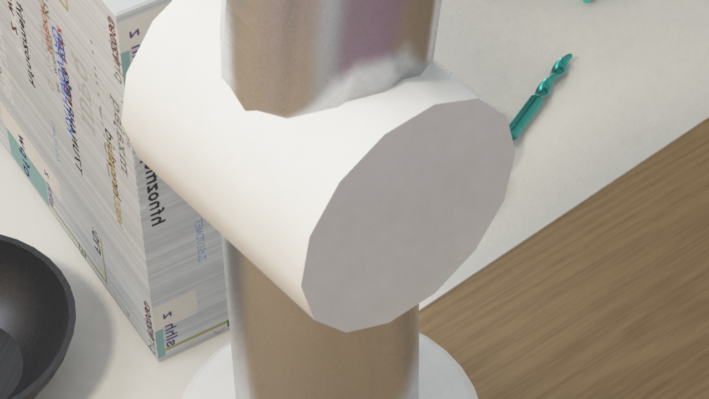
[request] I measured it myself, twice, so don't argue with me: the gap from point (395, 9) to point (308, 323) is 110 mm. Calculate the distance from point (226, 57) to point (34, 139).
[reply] 216 mm
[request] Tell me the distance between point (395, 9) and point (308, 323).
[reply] According to the information above, 110 mm.
